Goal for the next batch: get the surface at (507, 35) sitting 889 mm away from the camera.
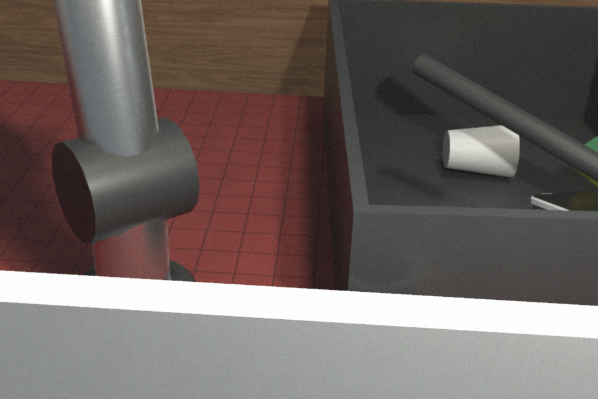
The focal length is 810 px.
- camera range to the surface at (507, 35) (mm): 1138
